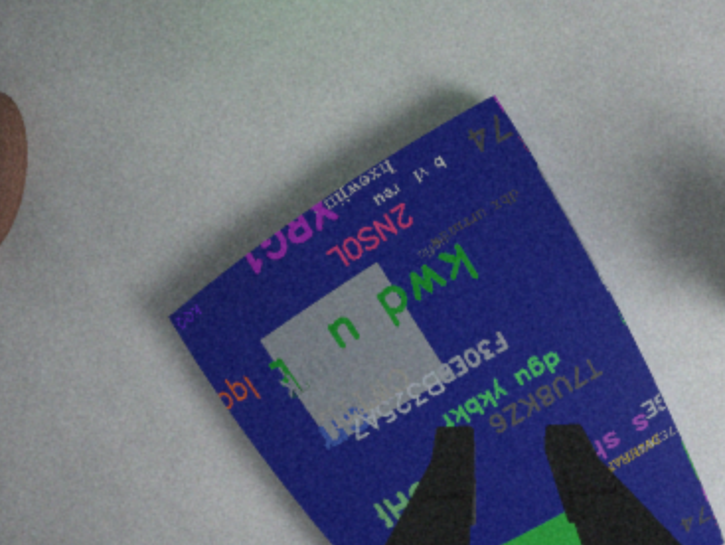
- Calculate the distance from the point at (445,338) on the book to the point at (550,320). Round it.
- around 4 centimetres
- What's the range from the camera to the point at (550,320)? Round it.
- around 17 centimetres
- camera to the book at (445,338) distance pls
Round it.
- around 18 centimetres
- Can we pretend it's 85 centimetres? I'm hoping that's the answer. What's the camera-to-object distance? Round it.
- around 18 centimetres
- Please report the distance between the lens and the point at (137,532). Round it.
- around 23 centimetres
